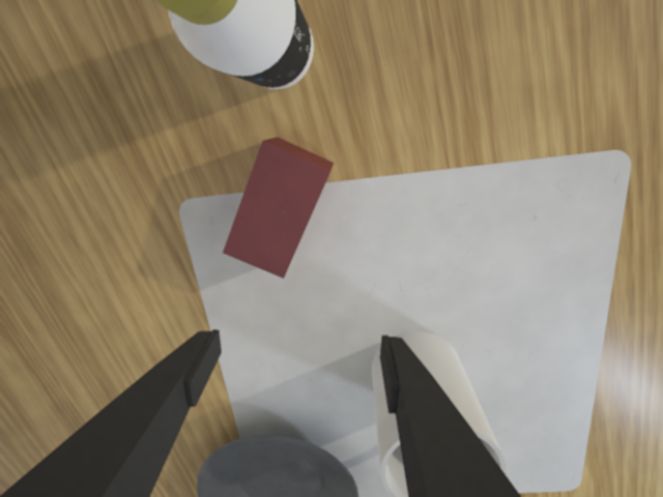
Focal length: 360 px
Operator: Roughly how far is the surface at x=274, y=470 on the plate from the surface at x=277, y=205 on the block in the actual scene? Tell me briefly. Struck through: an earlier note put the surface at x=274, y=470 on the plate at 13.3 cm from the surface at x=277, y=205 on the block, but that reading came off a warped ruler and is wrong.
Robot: About 30.4 cm apart.
